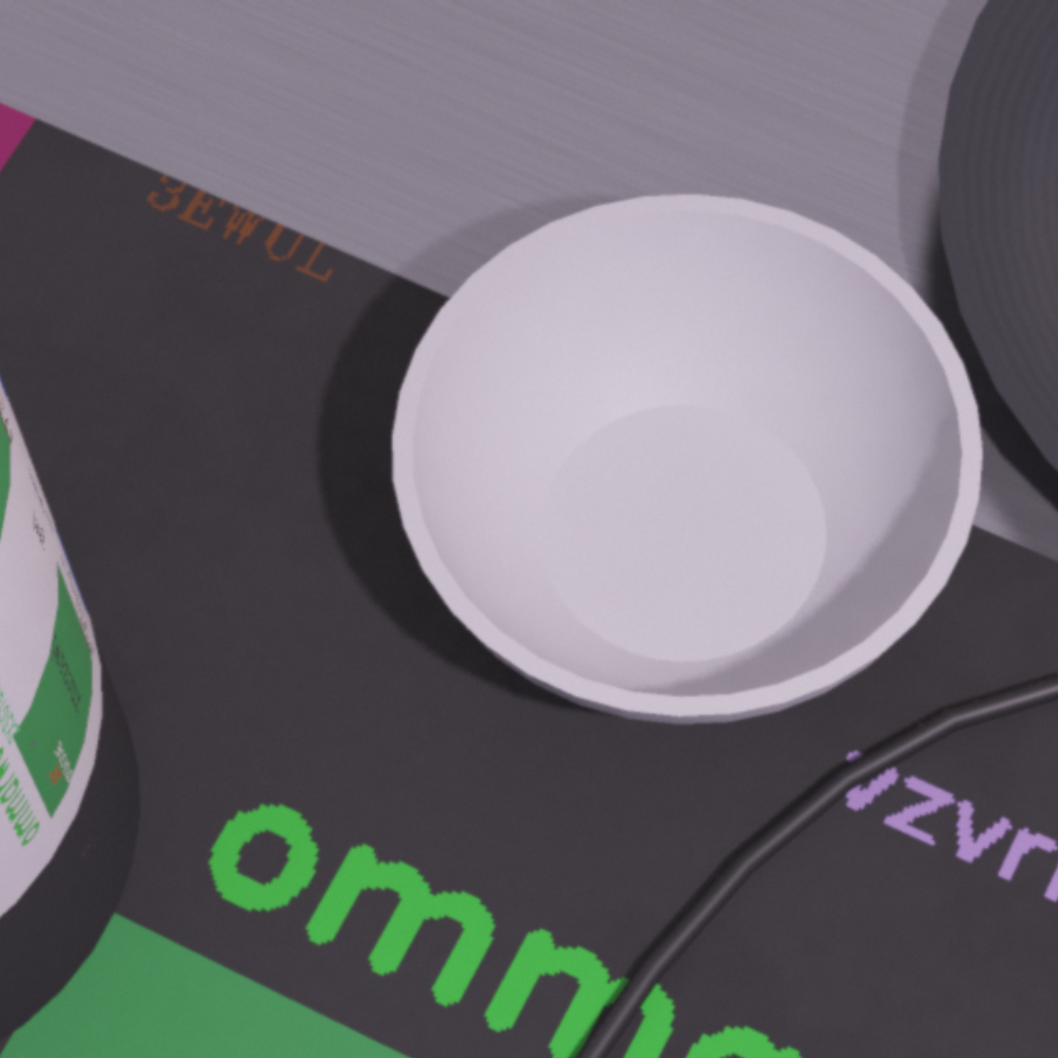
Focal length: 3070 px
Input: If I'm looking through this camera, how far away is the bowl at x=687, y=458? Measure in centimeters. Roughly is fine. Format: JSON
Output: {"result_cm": 50}
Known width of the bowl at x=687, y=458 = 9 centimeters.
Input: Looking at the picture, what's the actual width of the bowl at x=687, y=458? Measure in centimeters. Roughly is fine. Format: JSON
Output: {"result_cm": 9}
